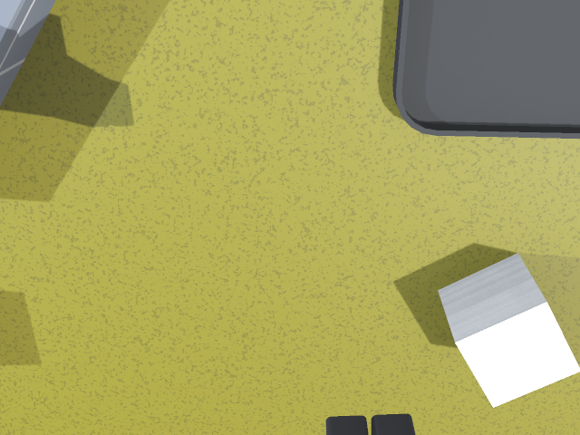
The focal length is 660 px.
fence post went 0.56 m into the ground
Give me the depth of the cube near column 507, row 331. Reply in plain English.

Depth: 0.24 m.

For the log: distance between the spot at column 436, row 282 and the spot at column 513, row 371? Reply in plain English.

0.05 m

